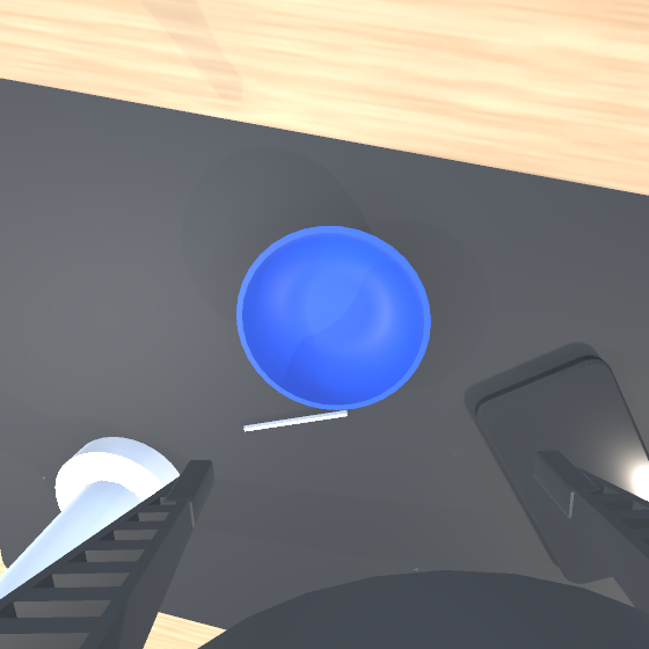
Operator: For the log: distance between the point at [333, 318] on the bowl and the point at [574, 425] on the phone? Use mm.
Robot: 148
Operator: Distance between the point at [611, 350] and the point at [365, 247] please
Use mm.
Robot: 145
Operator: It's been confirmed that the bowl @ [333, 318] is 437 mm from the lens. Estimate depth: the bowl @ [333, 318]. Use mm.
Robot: 437
